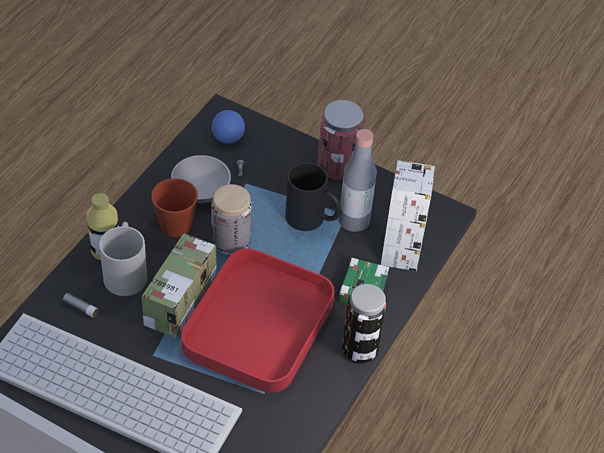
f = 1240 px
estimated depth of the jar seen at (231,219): 2.2 m
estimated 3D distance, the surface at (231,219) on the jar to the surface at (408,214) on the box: 0.3 m
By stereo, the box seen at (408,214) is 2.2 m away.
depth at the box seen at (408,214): 2.2 m
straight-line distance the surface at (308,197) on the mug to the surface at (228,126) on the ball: 0.3 m
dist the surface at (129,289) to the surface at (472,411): 1.1 m
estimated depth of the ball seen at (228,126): 2.5 m
